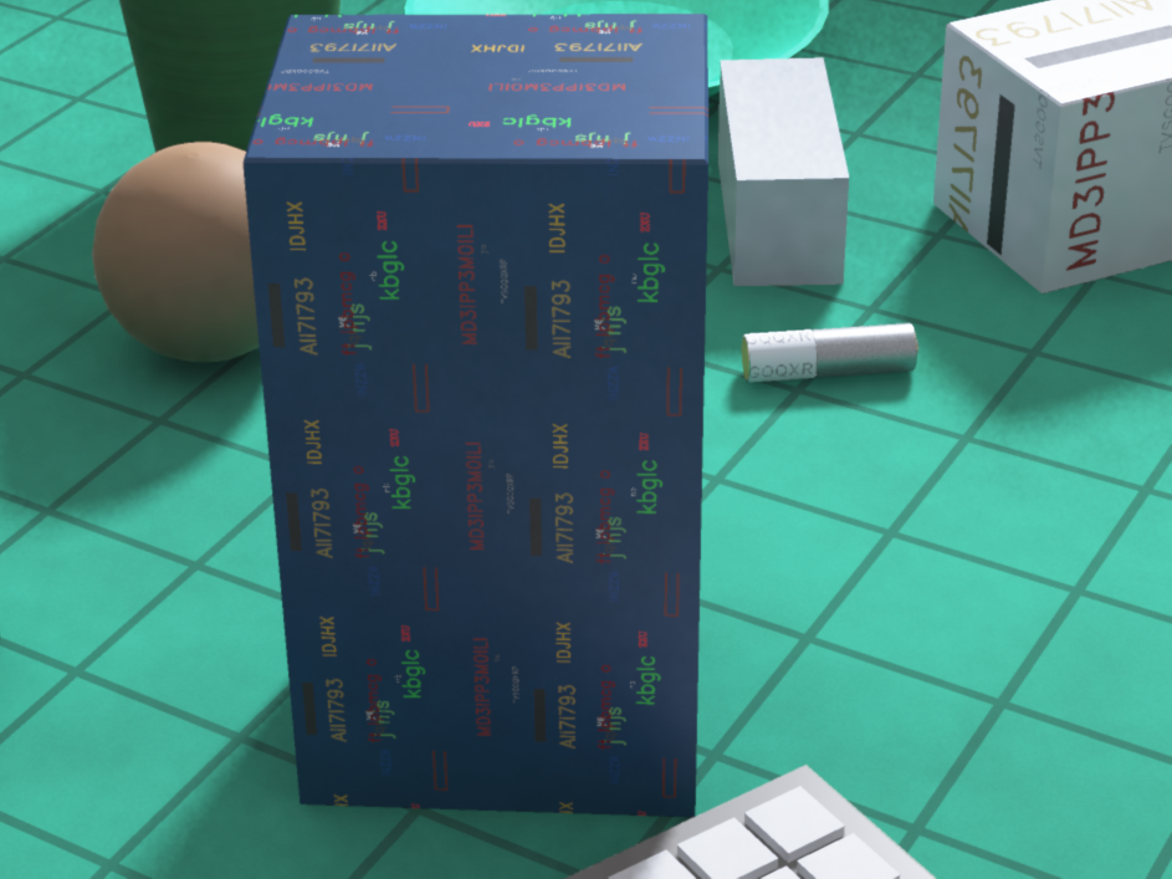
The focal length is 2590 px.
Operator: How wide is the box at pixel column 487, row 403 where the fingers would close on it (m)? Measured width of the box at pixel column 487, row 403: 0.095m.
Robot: 0.095m
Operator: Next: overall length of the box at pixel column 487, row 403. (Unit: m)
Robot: 0.189m
